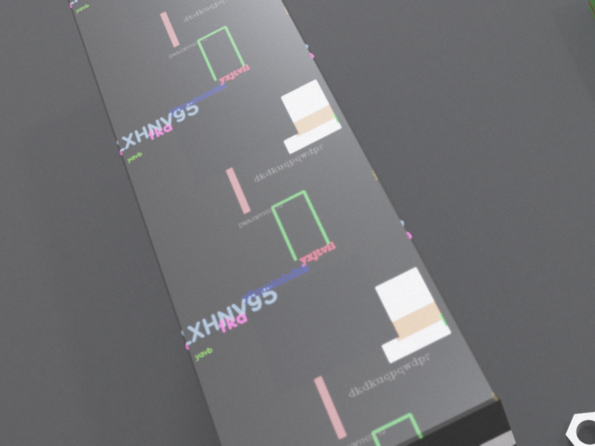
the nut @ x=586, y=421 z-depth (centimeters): 38.9
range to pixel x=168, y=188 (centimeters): 27.1
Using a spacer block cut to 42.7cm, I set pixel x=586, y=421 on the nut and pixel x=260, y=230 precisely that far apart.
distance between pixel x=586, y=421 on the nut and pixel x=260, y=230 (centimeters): 42.7
